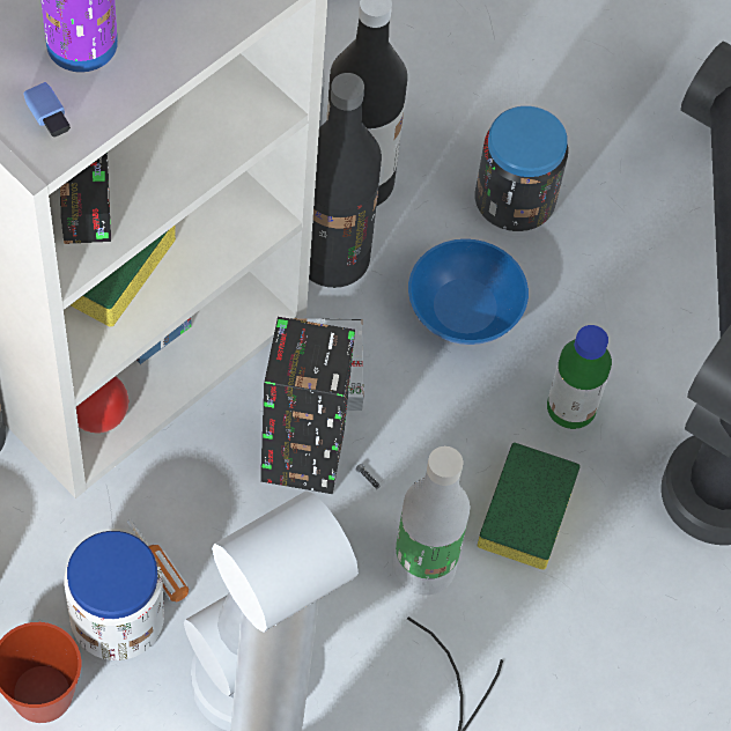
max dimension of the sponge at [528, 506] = 0.11 m
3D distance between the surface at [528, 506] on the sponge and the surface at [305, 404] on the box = 0.27 m
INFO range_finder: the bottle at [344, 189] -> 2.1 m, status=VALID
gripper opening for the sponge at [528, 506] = 0.07 m
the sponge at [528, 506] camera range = 2.11 m
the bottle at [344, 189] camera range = 2.1 m
